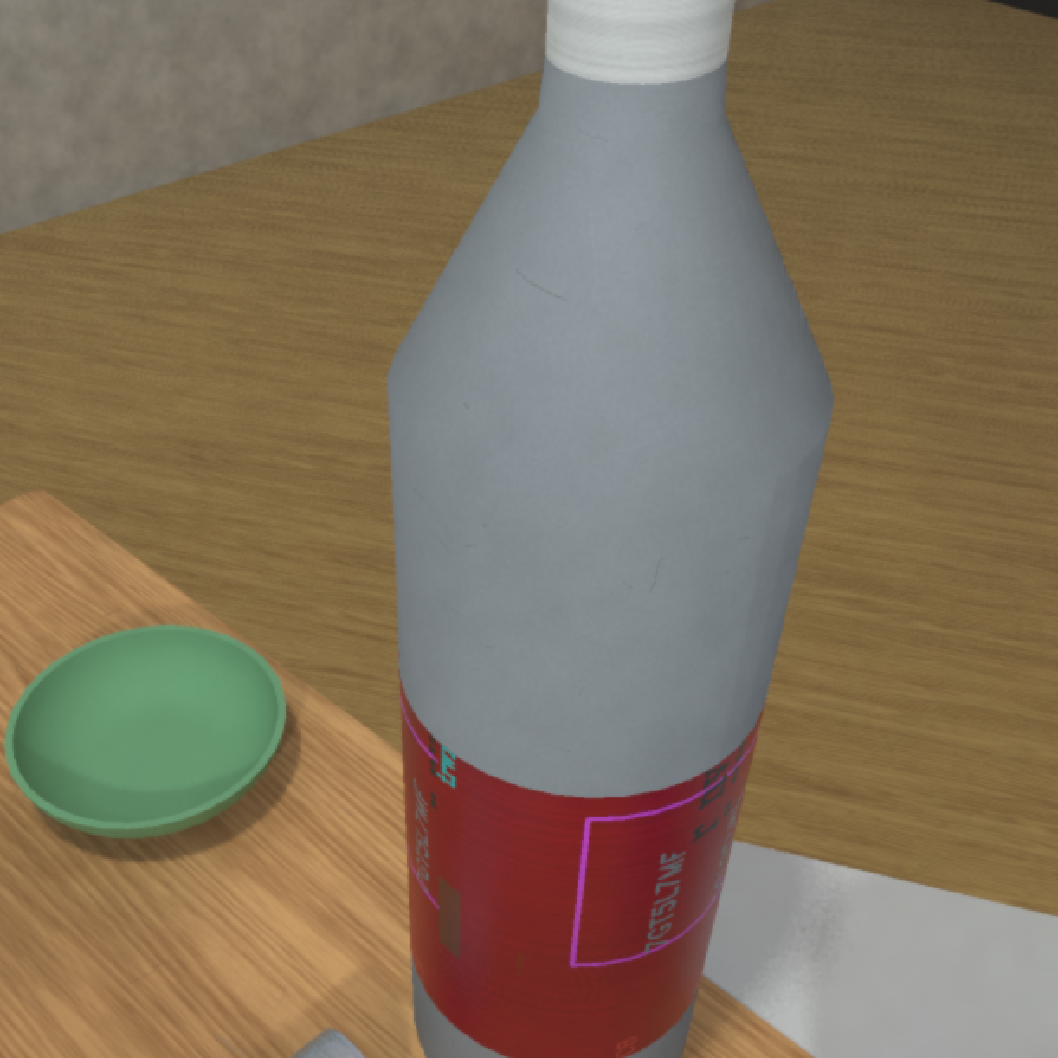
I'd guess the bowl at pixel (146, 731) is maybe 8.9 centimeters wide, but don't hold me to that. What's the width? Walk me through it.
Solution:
Depth ≈ 47.7 cm
Edge pixels: (13, 776), (281, 687)
Size in pixels = √((281 − 13)² + (776 − 687)²) = 282 px
Focal length ≈ 1280 px
True size = depth × size in pixels / focal length = 47.7 × 282 / 1280 = 10.5 cm
